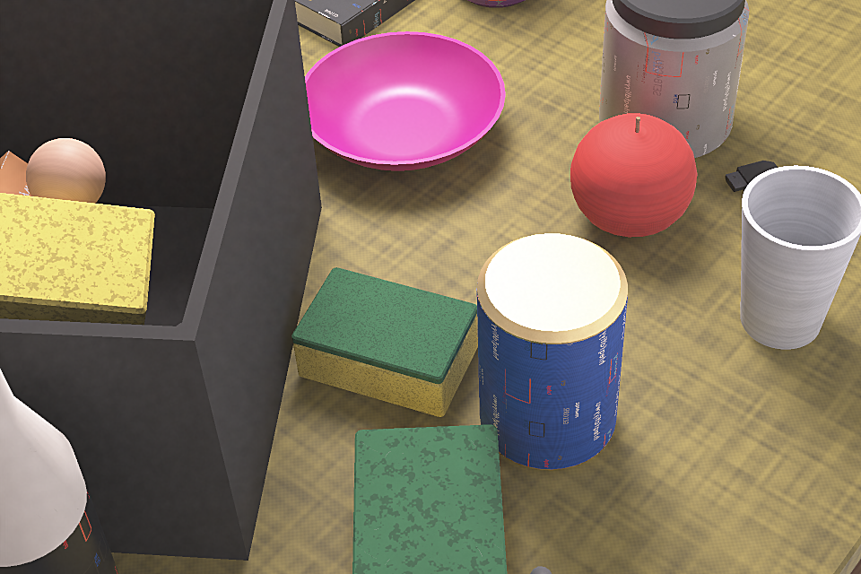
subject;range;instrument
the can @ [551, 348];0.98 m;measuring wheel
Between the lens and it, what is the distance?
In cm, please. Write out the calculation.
Distance = 98.0 cm (as stated)
There's nothing to calculate: the depth is 98.0 cm.
